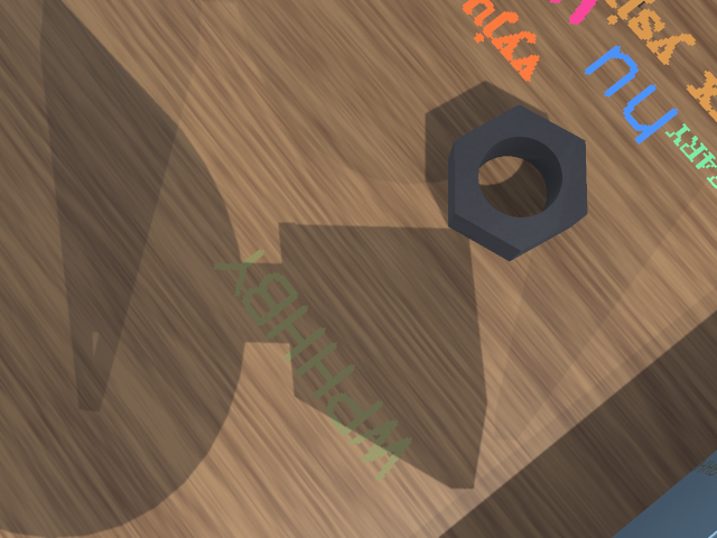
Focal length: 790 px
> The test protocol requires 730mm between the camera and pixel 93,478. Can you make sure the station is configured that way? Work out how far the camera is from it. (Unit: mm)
163mm
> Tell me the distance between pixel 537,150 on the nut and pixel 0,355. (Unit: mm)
121mm
